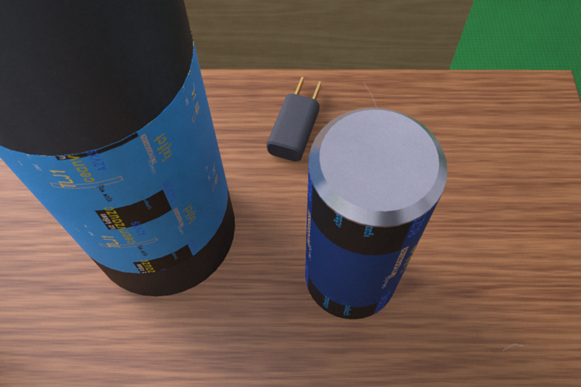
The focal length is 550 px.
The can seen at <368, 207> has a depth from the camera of 20 centimetres.
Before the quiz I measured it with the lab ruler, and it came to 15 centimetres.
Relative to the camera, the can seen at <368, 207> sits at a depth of 15 centimetres.
